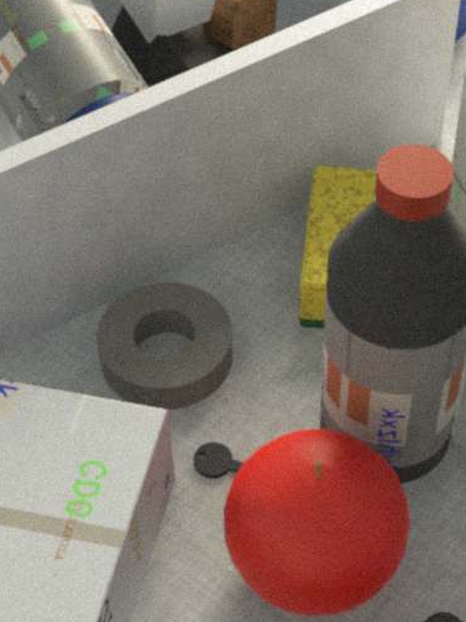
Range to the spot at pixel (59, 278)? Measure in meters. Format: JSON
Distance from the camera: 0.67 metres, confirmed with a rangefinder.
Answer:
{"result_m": 0.67}
